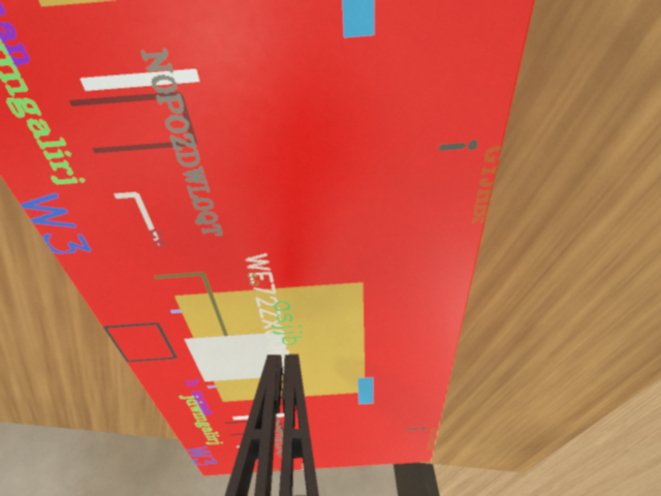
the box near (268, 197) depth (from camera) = 10.7 centimeters
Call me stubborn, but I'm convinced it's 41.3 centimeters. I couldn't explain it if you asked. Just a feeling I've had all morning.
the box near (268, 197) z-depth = 10.7 centimeters
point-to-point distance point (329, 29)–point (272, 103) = 2 centimeters
